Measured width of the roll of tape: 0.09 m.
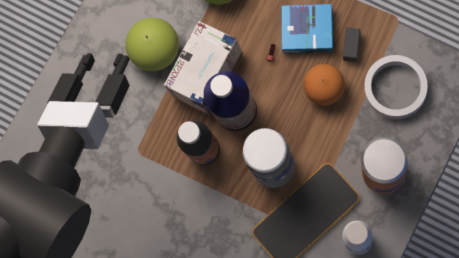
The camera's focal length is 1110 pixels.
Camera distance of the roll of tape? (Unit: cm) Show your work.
Actual size ≈ 9.0 cm (from the question)
Edges: (365, 87), (427, 87)
Apparent size = 427 - 365 = 62 px
Distance = focal length · actual size / apparent size = 1110 · 9.0 / 62 = 161.1 cm
